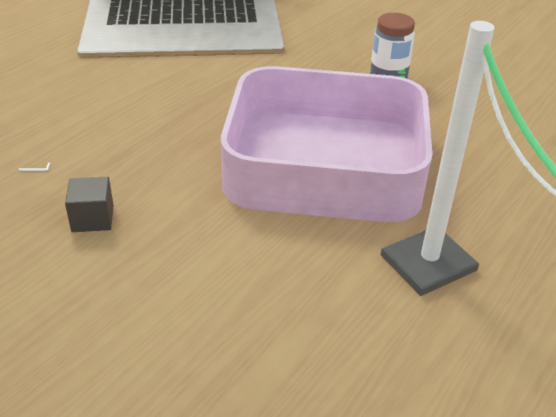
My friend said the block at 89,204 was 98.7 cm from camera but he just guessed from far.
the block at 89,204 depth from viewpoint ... 82.2 cm.
